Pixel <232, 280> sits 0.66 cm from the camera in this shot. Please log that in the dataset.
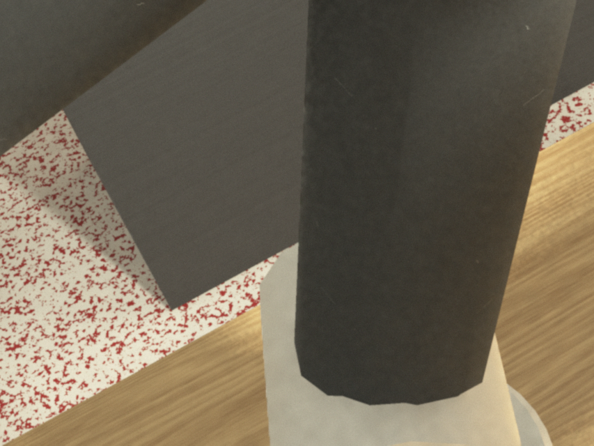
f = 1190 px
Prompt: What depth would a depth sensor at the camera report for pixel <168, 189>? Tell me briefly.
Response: Maybe 142.4 cm.

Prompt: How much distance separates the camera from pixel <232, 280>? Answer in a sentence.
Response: I think there's been a mix-up: it looks like 157.2 cm, not 0.66 cm.

